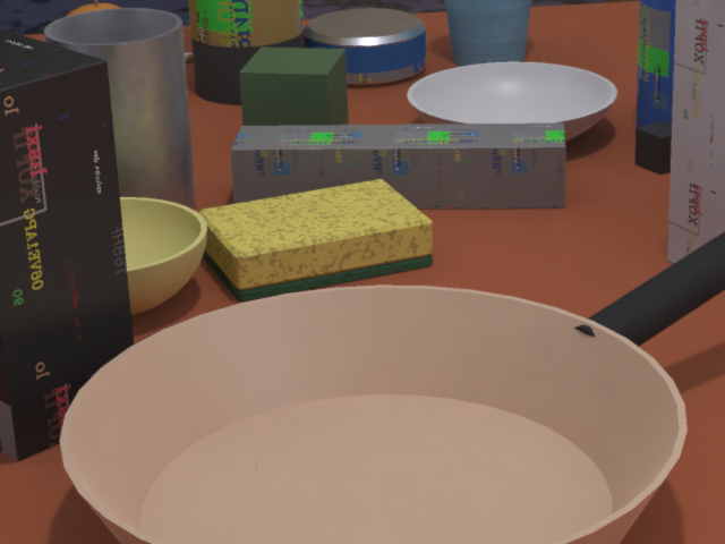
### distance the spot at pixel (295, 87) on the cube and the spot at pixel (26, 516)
427 mm

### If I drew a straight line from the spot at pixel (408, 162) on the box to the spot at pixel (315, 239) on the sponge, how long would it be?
115 mm

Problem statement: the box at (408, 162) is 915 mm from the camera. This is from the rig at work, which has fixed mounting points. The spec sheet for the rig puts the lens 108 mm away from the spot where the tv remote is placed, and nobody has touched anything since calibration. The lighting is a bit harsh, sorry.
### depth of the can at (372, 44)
1104 mm

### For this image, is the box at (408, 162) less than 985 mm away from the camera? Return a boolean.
true

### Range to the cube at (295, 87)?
986 mm

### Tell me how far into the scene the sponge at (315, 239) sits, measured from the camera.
829 mm

